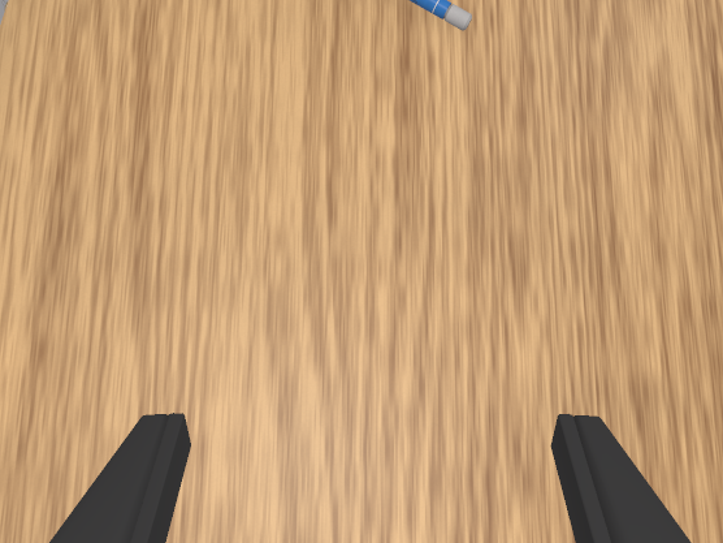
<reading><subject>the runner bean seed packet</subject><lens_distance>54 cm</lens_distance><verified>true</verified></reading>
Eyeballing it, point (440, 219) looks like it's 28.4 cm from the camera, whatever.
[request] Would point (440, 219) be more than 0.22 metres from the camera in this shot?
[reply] Yes
